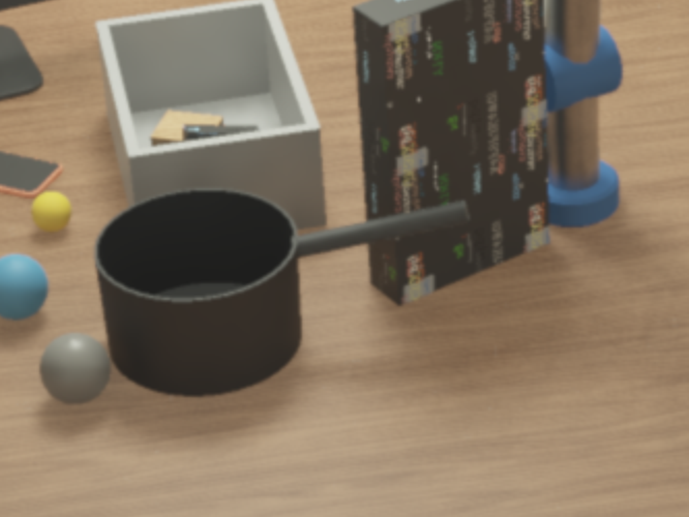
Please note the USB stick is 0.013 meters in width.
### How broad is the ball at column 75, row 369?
Approx. 0.07 meters.

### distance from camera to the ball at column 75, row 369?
Approx. 2.65 meters.

